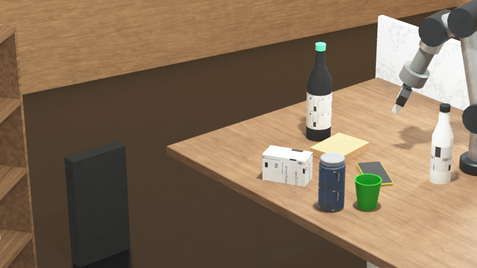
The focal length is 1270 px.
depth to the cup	3.43 m
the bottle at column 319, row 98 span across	0.07 m
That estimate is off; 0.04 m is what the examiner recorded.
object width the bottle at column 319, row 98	0.04 m
